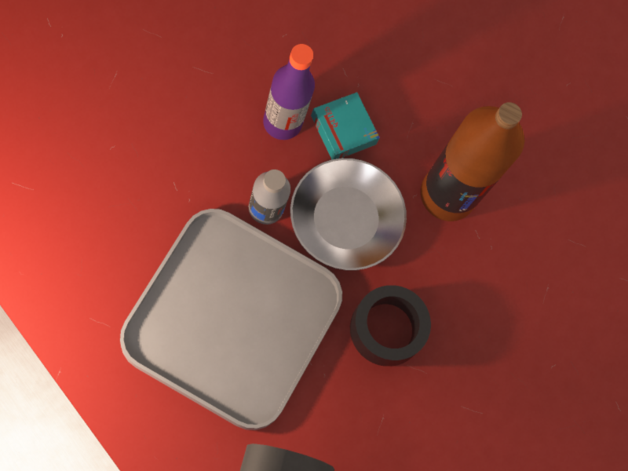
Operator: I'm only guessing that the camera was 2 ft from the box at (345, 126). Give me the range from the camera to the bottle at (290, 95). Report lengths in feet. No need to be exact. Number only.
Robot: 5
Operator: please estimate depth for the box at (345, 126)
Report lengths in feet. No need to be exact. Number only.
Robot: 6
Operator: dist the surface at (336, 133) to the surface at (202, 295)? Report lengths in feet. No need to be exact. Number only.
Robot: 1
